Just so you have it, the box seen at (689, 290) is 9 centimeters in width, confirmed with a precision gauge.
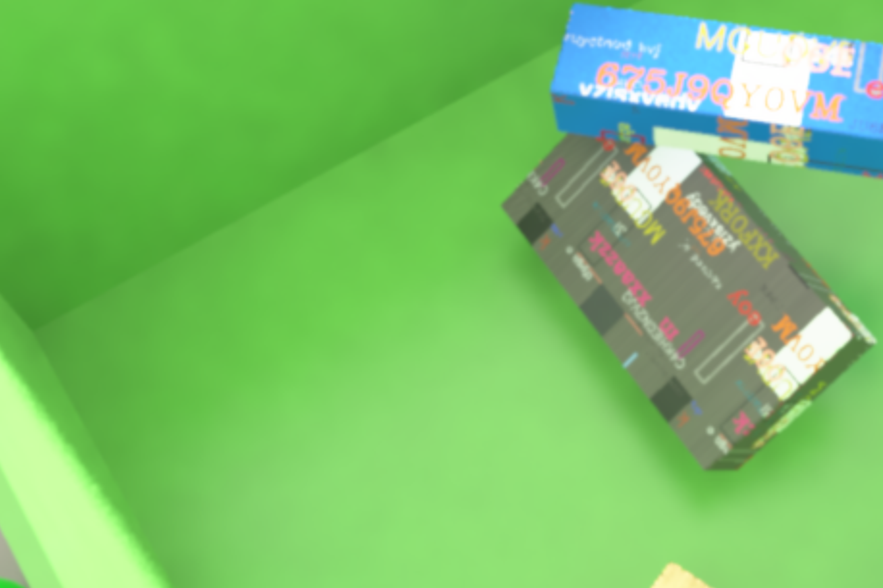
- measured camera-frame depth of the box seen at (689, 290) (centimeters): 58
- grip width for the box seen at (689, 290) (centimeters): 9
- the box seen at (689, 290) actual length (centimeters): 17
